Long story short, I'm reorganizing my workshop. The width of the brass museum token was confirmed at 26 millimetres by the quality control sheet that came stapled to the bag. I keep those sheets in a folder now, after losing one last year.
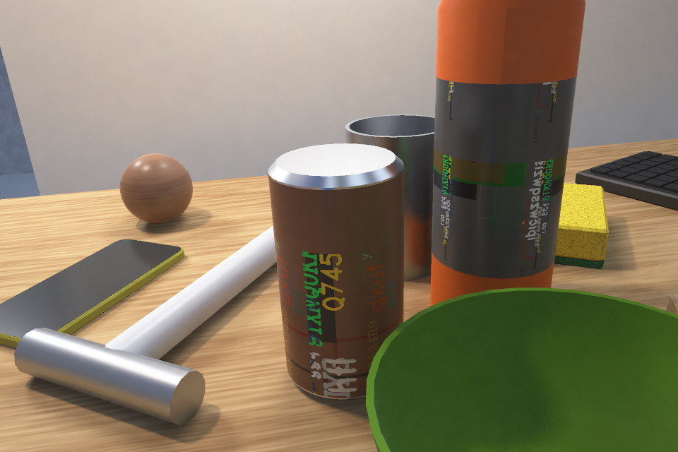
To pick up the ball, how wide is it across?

64 millimetres

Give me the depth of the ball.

489 millimetres

